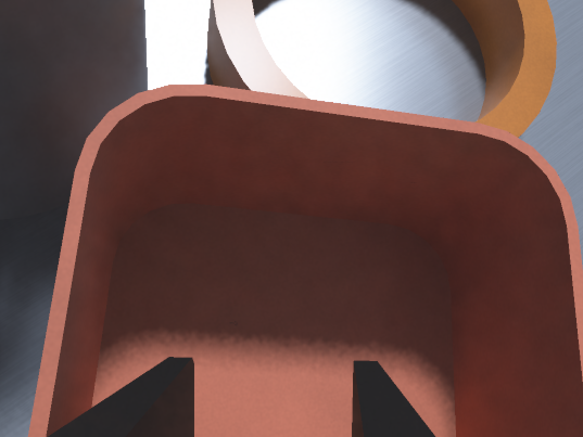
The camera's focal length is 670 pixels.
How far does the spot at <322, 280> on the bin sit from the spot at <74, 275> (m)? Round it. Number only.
0.08
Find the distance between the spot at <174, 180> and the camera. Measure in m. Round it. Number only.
0.15
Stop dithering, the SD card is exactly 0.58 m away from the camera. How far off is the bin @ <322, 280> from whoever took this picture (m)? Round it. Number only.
0.17
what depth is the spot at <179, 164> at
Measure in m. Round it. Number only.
0.15
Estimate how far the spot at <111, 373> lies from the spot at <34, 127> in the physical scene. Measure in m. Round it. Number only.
0.06
